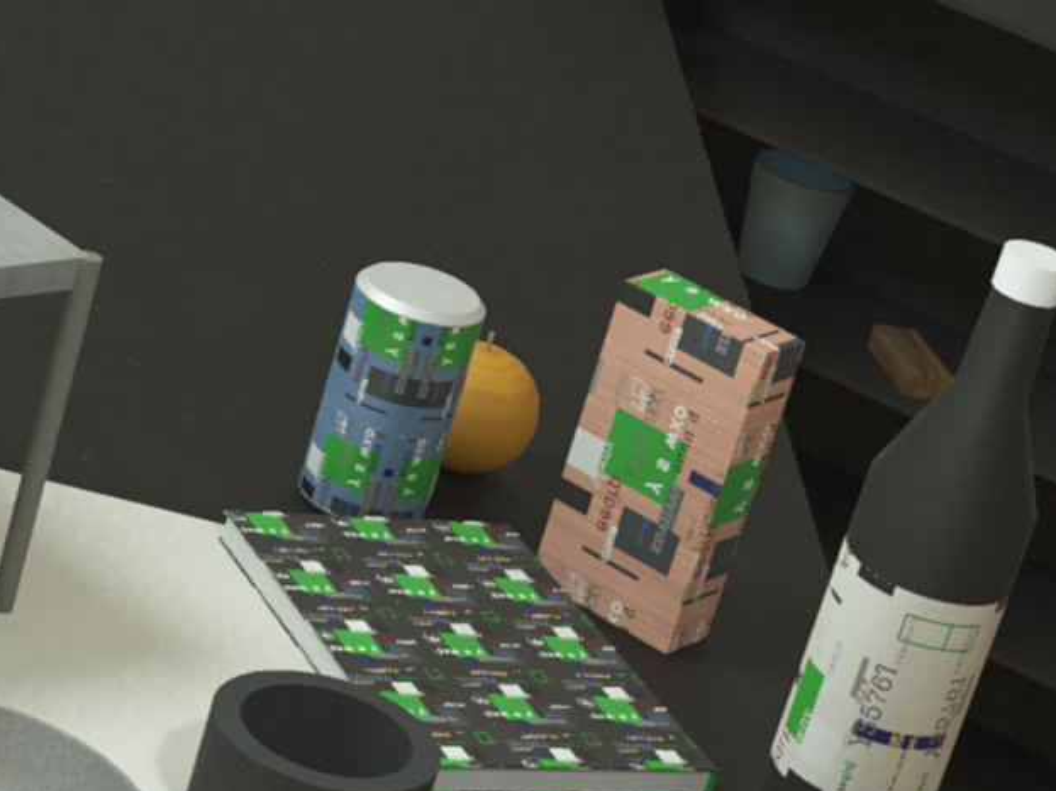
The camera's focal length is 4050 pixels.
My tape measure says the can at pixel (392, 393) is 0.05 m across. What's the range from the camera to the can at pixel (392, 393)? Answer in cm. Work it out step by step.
Physical span ≈ 5.0 cm (your figure)
Edge pixels: (329, 377), (455, 413)
Span in pixels = √((455 - 329)² + (413 - 377)²) = 131 px
Distance = focal length × physical span / span in pixels = 4050 × 5.0 / 131 = 154.6 cm
